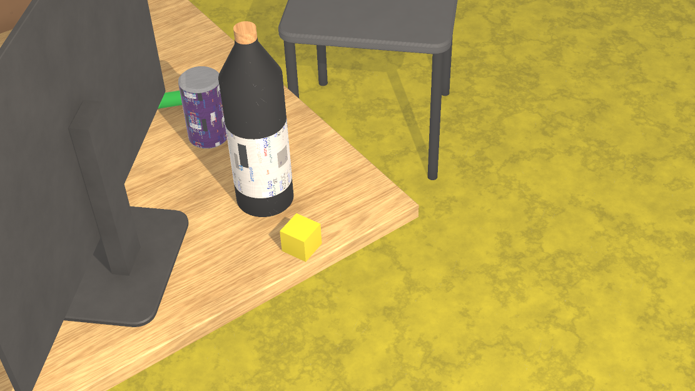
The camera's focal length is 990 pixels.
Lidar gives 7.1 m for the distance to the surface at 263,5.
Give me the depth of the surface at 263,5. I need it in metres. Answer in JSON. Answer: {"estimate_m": 7.1}
